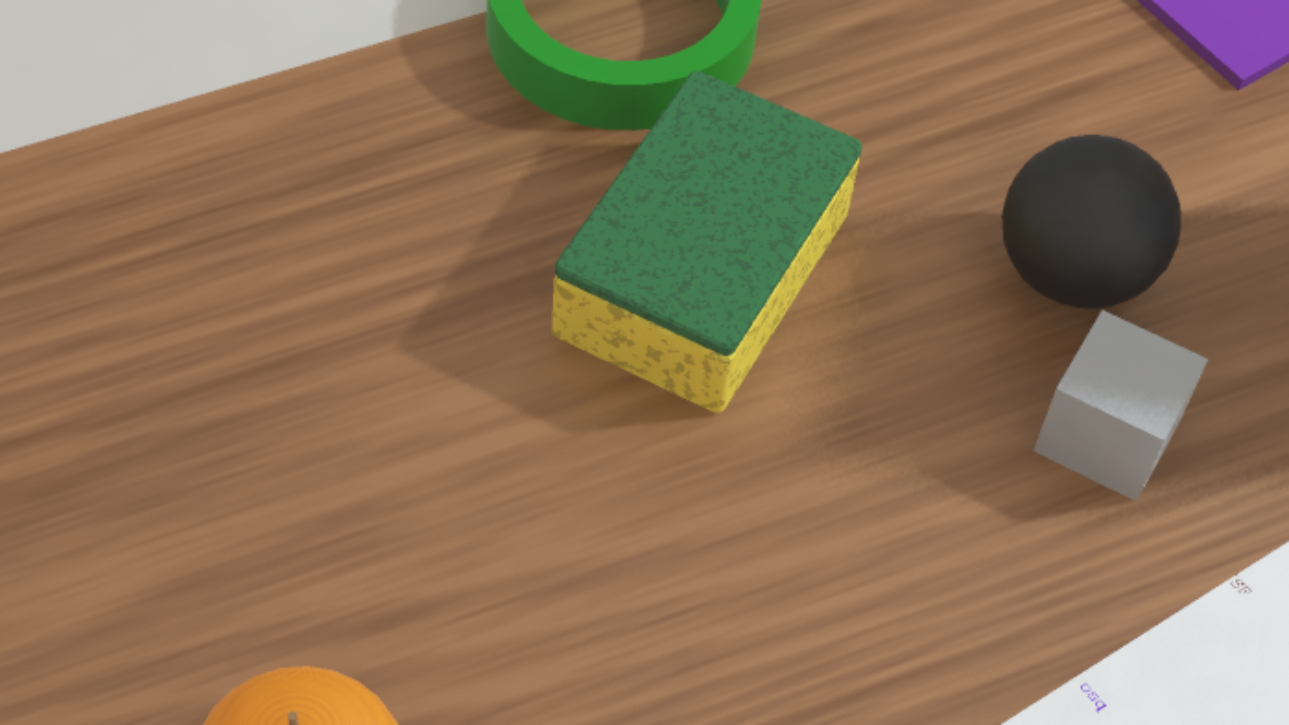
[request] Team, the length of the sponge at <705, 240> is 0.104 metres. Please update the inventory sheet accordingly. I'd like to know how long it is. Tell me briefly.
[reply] The true length of the sponge at <705, 240>, not its pixel size, is 0.104 metres.
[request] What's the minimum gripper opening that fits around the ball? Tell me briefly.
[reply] The span of the ball from edge to edge is 0.055 metres.
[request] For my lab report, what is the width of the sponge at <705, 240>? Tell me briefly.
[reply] The physical width of the sponge at <705, 240> comes out to 0.069 metres.
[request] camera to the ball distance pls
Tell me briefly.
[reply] In camera coordinates, the ball has a depth of 0.746 metres.
